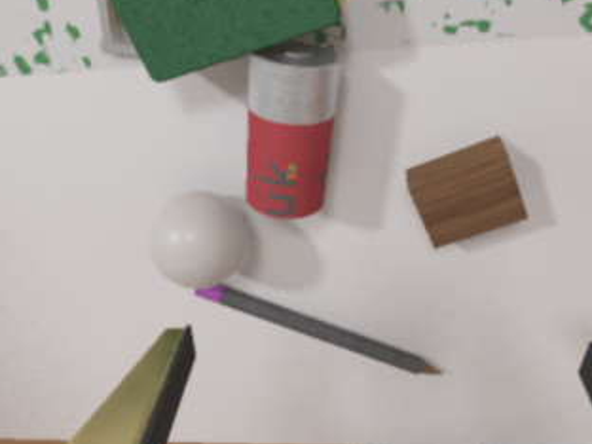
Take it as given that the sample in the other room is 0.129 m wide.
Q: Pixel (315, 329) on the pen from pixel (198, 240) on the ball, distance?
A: 0.091 m
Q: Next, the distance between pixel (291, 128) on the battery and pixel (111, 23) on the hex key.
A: 0.081 m
